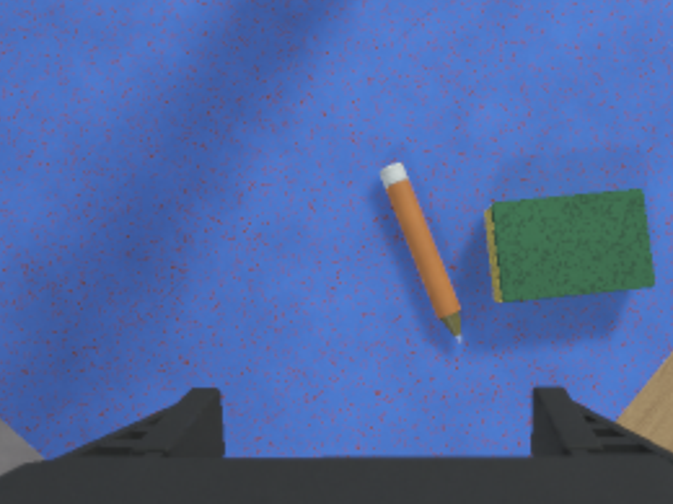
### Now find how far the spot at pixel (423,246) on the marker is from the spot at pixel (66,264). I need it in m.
0.26

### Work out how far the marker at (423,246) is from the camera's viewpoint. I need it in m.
0.392

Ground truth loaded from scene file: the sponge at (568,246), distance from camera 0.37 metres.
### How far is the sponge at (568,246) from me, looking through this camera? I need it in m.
0.37

